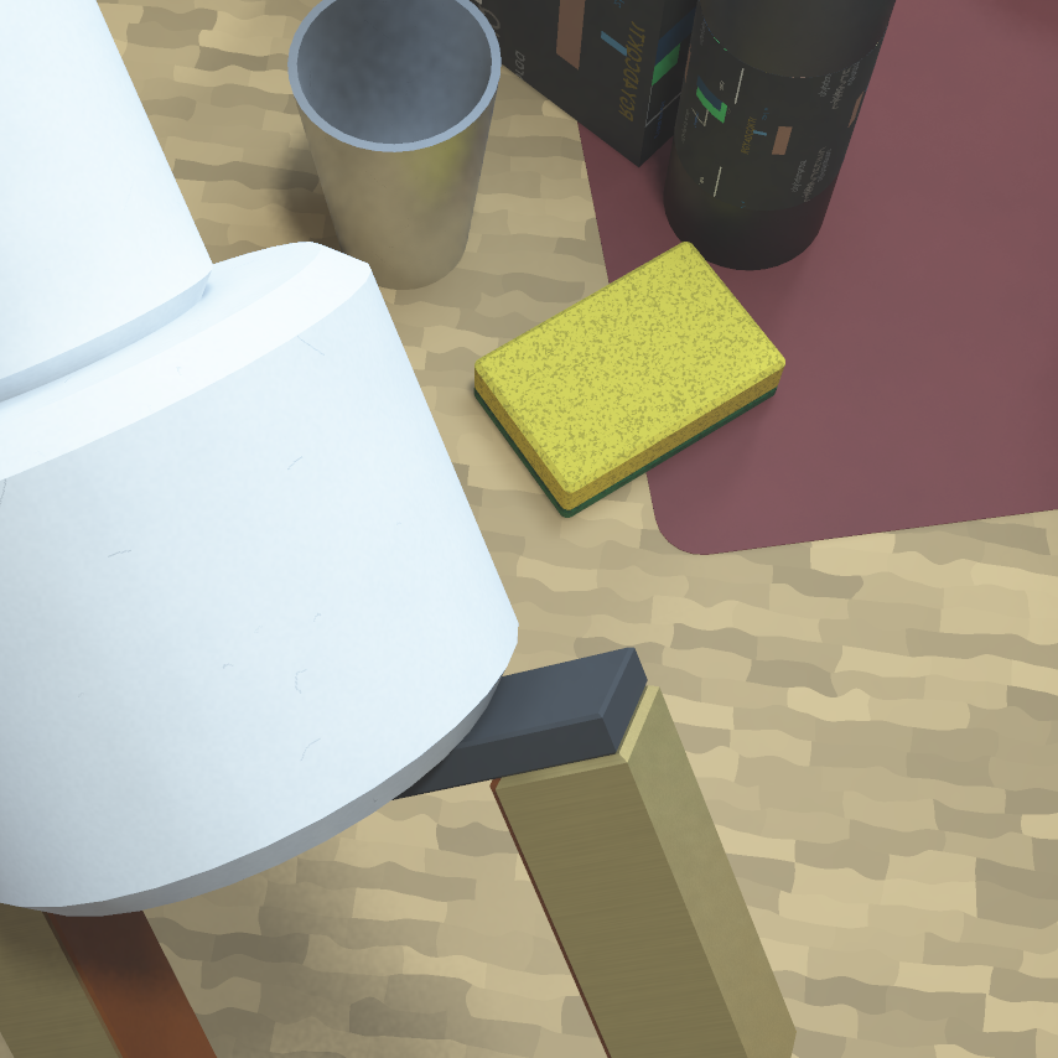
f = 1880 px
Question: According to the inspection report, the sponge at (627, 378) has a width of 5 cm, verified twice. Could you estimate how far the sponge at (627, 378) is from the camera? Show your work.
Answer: Physical span ≈ 5.0 cm, as given
Edges: (582, 299), (675, 454)
Span in pixels = sqrt((675 - 582)^2 + (454 - 299)^2) = 181 px
Depth = focal length * physical span / span in pixels = 1880 * 5.0 / 181 = 51.9 cm
